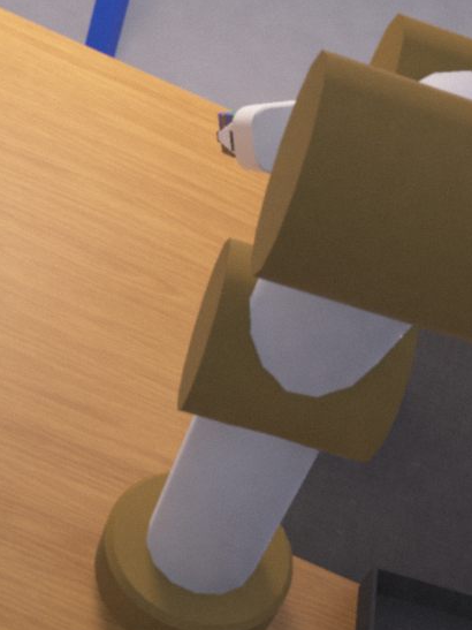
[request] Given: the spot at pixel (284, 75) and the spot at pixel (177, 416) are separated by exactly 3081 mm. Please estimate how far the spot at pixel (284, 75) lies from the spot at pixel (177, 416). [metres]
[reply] 3.081
